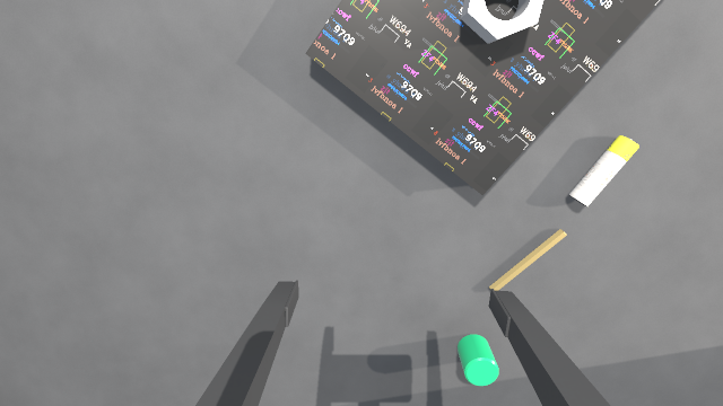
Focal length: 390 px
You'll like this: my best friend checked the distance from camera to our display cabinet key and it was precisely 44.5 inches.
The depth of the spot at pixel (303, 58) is 10.3 inches.
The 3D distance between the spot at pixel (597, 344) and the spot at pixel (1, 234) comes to 19 inches.
